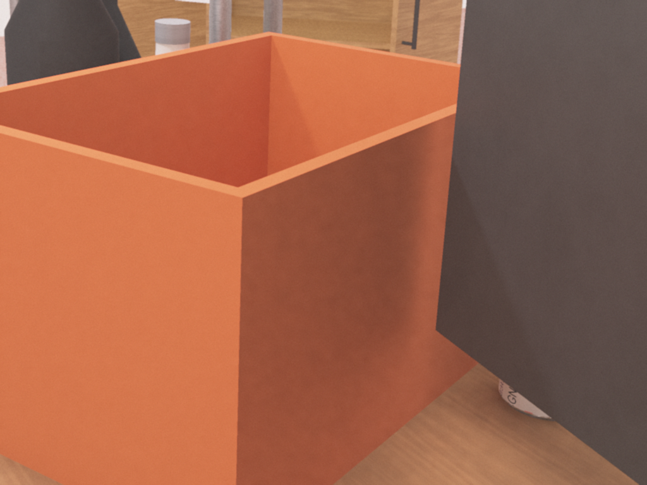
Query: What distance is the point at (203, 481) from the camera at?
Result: about 0.604 m
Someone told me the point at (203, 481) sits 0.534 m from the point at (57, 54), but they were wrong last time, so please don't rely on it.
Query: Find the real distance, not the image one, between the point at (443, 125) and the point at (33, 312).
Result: about 0.284 m
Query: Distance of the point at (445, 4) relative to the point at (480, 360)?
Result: about 1.961 m
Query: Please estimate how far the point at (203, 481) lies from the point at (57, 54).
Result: about 0.372 m
